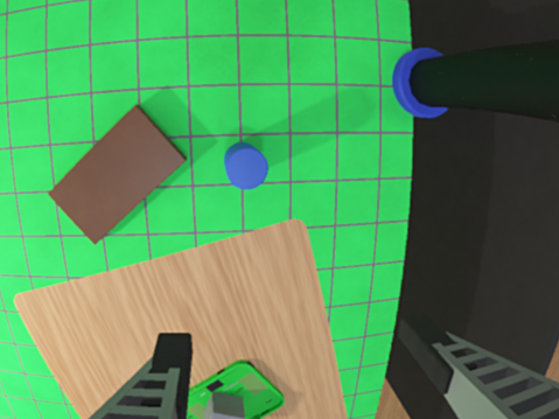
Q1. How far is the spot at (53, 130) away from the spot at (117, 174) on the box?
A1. 10.6 cm.

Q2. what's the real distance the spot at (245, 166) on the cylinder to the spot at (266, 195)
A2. 9 cm.

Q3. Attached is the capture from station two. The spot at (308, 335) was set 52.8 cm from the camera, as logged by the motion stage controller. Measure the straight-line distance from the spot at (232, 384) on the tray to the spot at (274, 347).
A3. 8.8 cm.

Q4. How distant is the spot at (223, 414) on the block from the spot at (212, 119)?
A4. 39.9 cm.

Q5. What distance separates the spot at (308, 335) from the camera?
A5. 52.8 cm.

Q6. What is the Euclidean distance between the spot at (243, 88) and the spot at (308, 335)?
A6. 34.6 cm.

